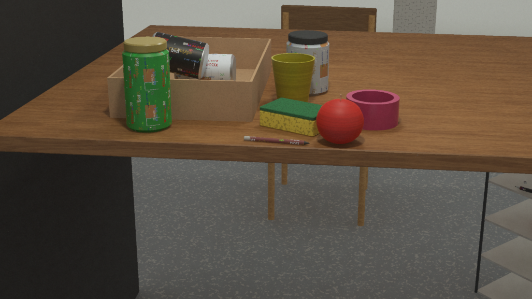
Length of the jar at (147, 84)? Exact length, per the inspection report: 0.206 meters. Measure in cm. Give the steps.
True span = 20.6 cm, as given
No estimate is needed, so the answer is 20.6 cm.
